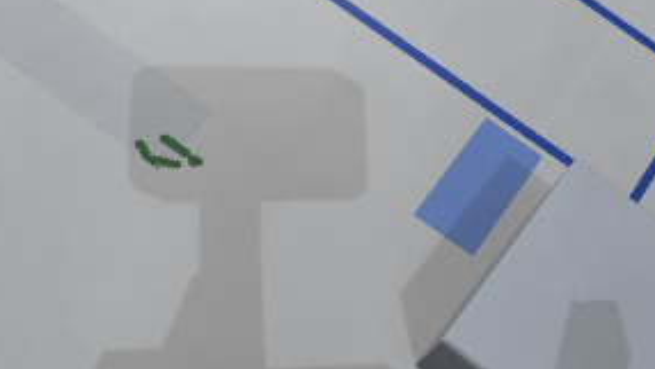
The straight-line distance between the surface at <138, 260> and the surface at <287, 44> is 0.072 m.
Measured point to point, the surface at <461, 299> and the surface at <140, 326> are 0.081 m apart.
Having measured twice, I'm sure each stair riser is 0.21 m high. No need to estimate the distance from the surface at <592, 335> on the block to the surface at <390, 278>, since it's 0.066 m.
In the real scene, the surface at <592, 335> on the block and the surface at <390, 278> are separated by 0.066 m, point to point.
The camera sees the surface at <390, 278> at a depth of 0.199 m.
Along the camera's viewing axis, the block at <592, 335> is 0.144 m out.
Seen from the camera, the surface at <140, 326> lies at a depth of 0.196 m.
